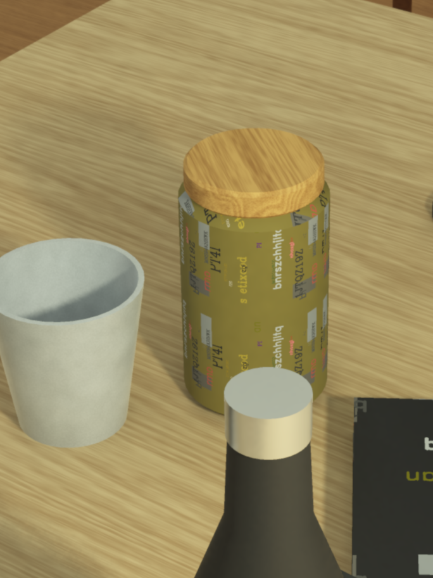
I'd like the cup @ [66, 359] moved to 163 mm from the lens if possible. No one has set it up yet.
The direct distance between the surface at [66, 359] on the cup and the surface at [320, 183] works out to 156 mm.
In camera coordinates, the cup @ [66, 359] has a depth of 950 mm.
